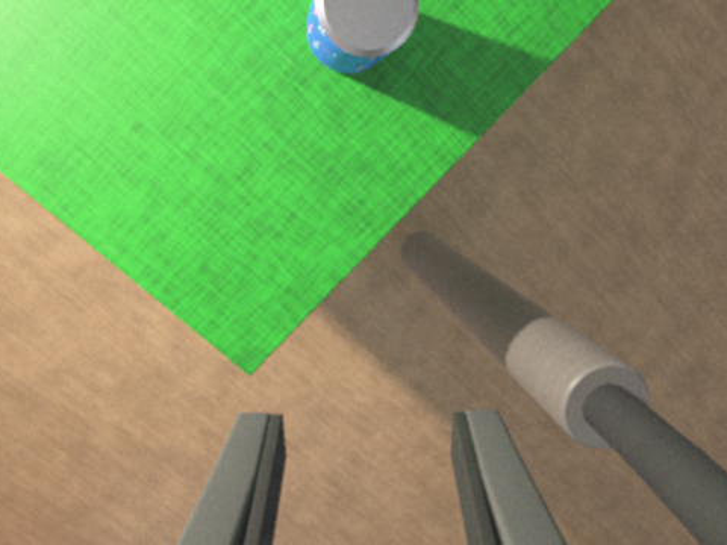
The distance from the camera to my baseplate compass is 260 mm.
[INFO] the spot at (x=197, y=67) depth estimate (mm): 488
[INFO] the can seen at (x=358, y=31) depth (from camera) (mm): 384
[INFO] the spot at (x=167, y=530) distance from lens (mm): 1414
